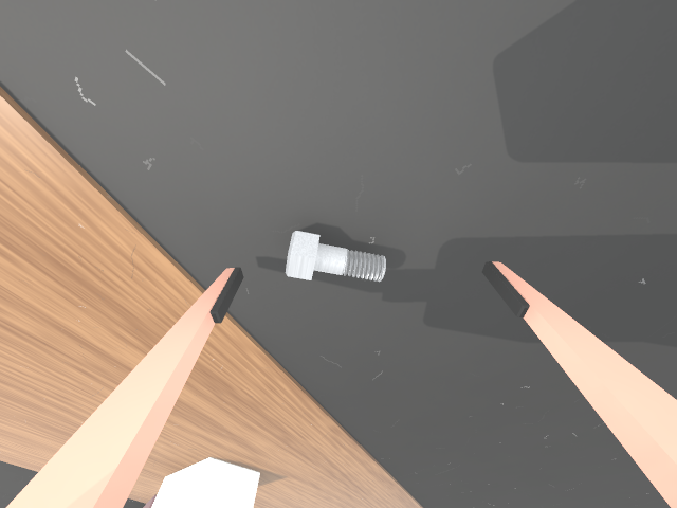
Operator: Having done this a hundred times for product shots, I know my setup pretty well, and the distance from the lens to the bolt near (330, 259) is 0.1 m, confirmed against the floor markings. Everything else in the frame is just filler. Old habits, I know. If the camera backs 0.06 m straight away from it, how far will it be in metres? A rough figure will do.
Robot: 0.16 m
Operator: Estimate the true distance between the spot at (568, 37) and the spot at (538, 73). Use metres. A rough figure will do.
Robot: about 0.01 m
